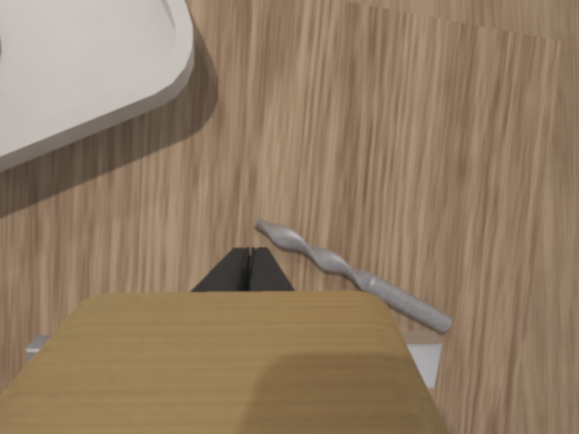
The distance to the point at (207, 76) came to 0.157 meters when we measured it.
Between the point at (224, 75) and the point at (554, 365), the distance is 0.223 meters.
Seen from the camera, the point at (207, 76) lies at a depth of 0.157 meters.
